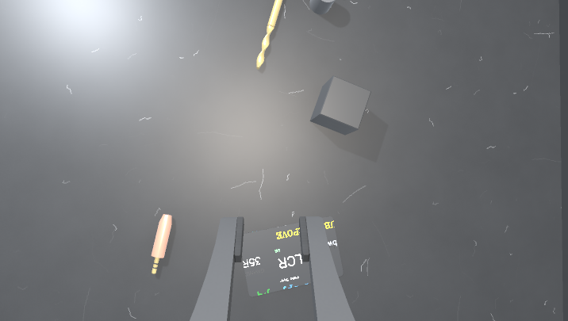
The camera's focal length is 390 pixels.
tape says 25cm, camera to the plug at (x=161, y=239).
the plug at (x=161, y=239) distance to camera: 25cm
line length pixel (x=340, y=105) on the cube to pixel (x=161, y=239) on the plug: 15cm
